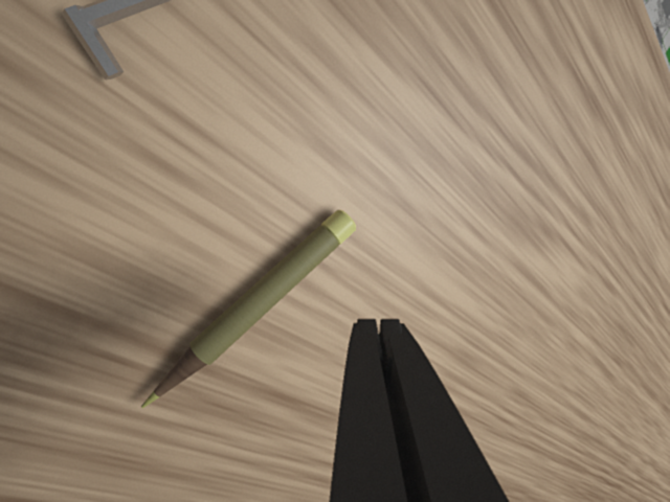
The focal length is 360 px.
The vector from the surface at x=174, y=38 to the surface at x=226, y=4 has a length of 1 inch.
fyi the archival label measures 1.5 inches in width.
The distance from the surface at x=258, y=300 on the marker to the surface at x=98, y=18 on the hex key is 5 inches.
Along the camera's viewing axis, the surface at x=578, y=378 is 13 inches out.
